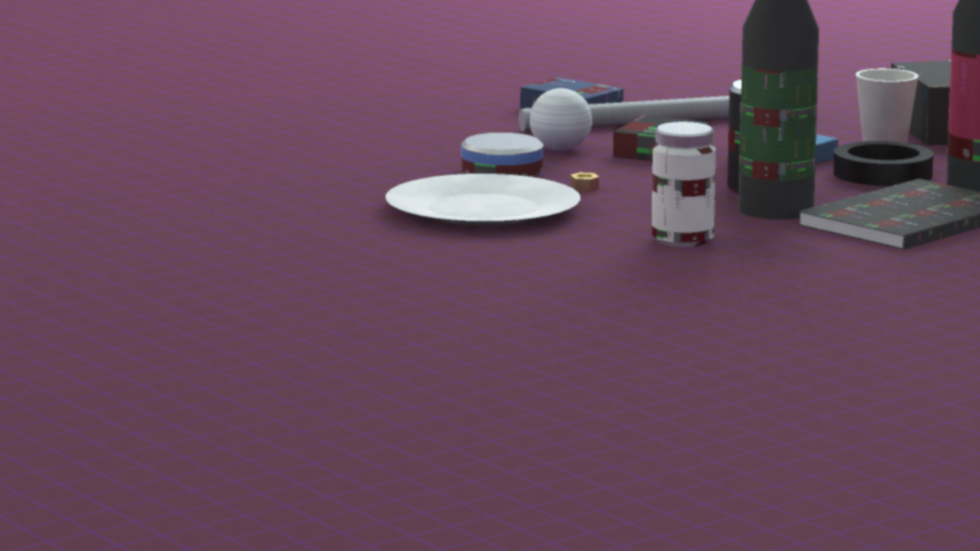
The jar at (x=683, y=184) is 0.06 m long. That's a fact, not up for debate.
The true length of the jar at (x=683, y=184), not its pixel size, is 0.06 m.
